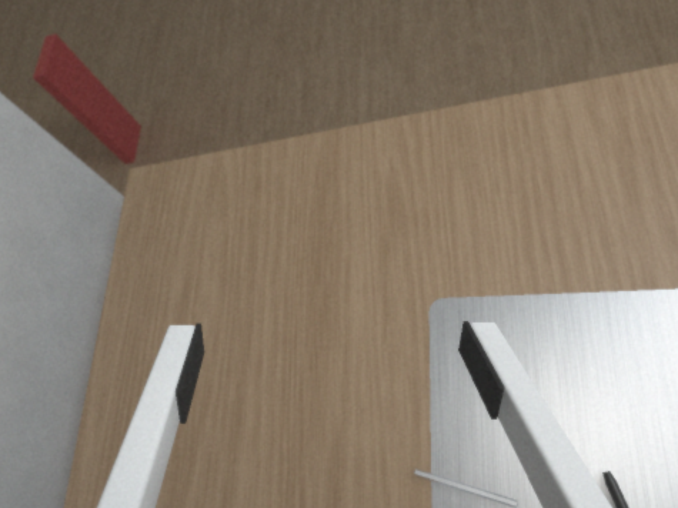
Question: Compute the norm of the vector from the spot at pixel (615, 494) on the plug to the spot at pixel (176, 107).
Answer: 184.5 centimetres

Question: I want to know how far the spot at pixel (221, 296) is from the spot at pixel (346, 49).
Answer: 146.3 centimetres

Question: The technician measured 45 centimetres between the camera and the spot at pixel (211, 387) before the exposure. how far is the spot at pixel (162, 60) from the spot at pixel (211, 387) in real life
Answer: 187.3 centimetres

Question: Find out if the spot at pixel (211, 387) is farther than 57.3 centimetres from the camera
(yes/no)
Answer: No

